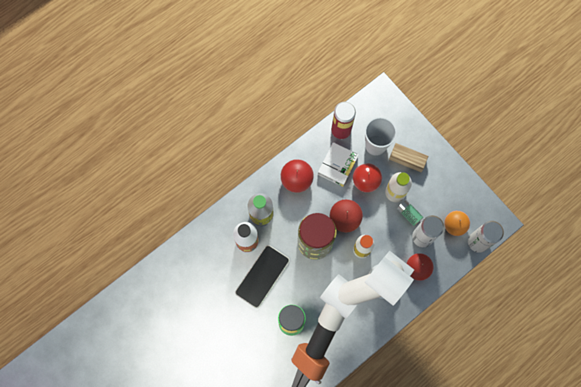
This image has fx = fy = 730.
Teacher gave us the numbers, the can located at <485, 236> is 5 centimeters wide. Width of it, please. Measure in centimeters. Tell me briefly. 5 centimeters wide.
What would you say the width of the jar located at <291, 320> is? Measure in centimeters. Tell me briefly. 6 centimeters
